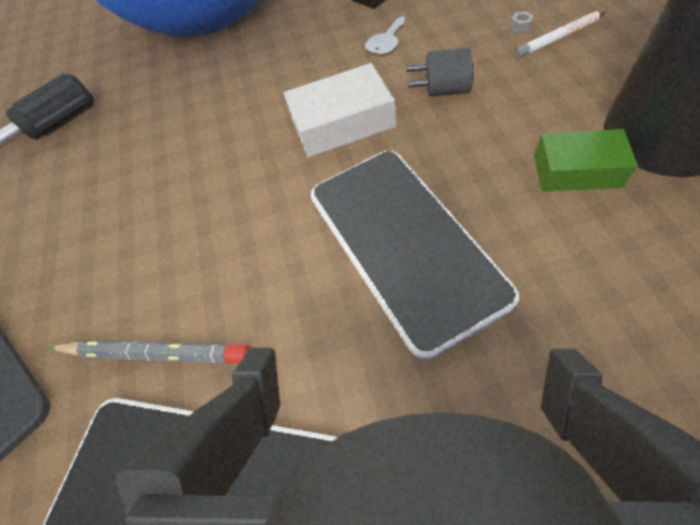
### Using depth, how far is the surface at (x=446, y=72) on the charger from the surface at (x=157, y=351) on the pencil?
approx. 27.4 cm

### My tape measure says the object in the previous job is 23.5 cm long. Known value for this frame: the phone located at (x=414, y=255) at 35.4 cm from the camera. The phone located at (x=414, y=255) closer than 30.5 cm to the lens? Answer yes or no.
no

